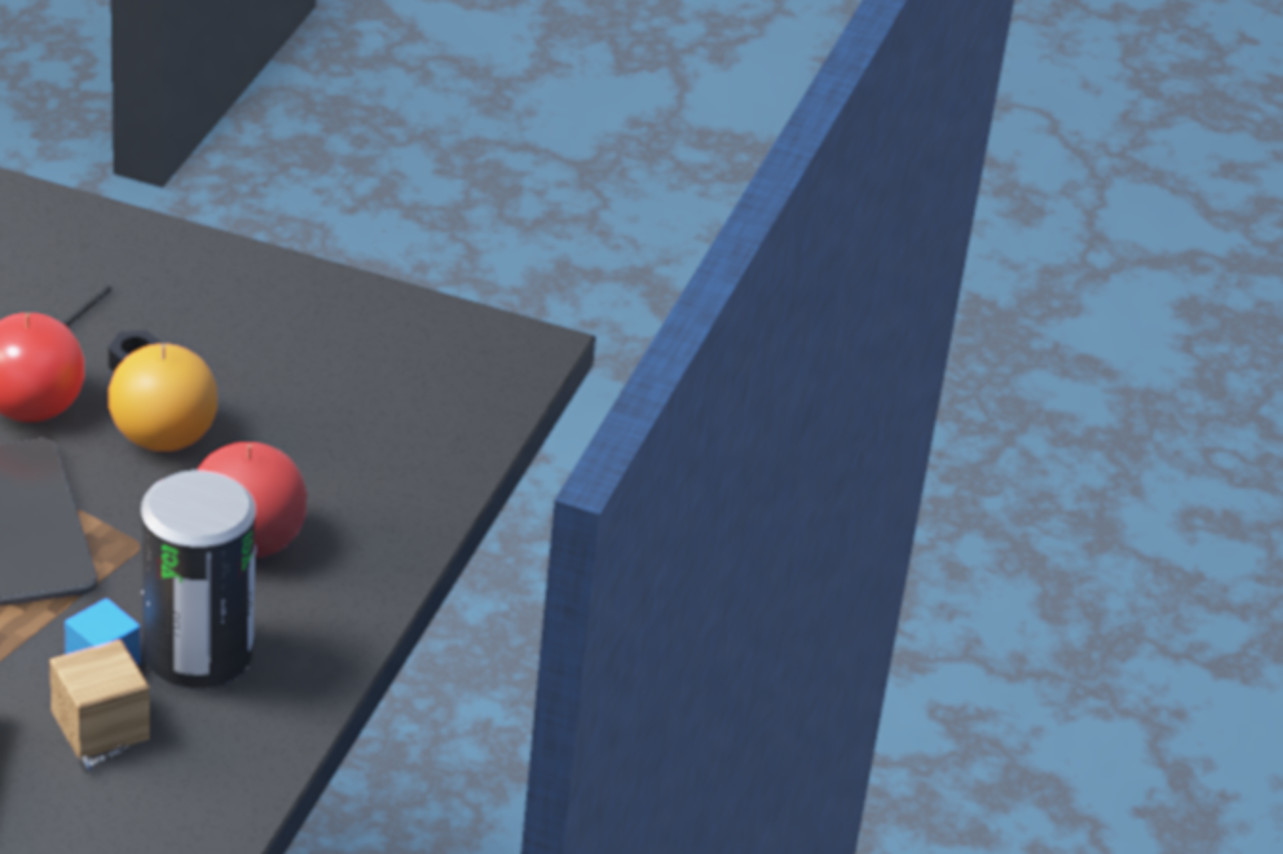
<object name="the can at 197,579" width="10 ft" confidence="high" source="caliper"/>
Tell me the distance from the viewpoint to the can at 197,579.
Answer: 6.5 ft
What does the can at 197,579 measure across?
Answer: 10 ft can't be right. It looks like about 0.2 ft.
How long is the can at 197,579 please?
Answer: 0.4 ft
